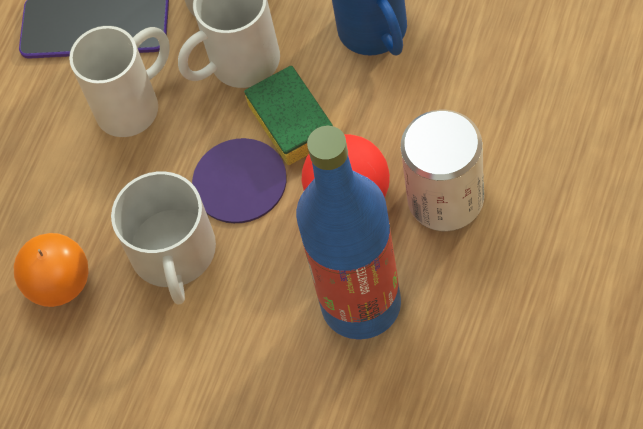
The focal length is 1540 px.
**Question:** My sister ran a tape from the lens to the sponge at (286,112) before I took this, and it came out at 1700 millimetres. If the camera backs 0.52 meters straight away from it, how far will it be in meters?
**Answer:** That would be 2.22 meters.

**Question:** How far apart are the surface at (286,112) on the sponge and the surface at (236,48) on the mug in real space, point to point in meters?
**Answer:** Straight line: 0.09 meters.

